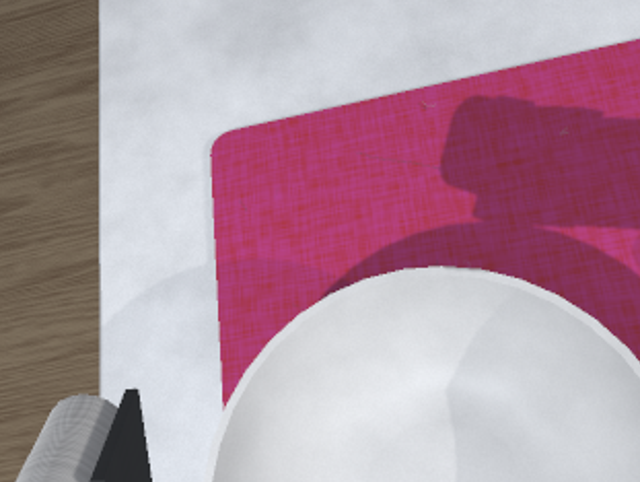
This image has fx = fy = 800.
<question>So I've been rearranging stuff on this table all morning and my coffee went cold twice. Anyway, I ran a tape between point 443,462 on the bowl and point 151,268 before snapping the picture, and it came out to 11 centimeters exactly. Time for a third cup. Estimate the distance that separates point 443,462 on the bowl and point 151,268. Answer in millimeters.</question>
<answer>110 mm.</answer>
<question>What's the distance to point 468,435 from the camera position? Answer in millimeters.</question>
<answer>211 mm.</answer>
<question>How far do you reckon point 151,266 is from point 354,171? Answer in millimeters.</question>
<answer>72 mm.</answer>
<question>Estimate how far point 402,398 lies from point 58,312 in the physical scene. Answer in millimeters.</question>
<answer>920 mm.</answer>
